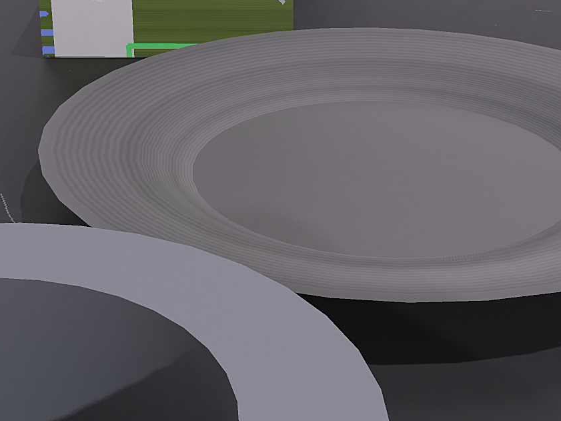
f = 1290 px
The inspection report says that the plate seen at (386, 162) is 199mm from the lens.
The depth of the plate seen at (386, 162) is 199mm.
